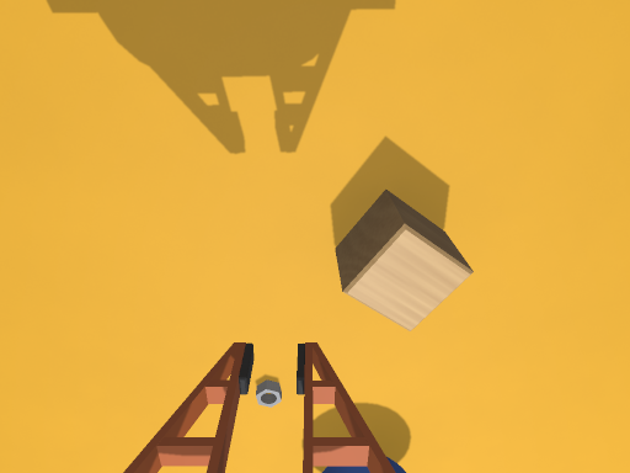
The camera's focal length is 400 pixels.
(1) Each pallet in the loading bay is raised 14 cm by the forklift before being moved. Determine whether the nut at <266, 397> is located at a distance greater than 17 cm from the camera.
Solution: Yep
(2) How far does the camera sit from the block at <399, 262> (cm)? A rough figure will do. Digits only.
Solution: 15
